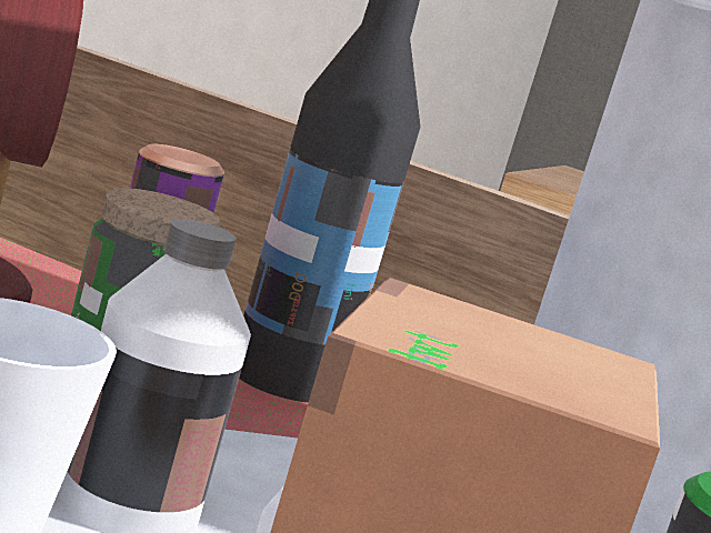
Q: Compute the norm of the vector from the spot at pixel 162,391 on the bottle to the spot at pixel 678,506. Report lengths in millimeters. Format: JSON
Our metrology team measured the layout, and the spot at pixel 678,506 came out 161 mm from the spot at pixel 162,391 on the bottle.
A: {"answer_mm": 161}
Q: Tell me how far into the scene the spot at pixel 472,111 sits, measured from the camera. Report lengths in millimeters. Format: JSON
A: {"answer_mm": 3222}
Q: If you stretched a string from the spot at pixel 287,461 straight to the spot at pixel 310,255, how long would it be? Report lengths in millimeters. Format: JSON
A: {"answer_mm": 110}
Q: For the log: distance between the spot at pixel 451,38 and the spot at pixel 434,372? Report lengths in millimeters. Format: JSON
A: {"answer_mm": 2960}
